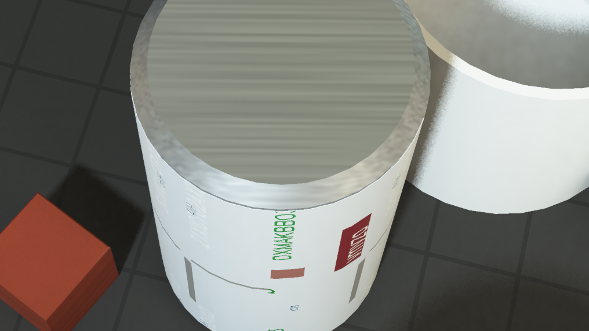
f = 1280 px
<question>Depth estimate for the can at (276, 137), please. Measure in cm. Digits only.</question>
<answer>27.1</answer>
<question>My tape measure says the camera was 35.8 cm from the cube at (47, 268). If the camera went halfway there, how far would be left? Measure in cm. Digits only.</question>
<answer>17.9</answer>
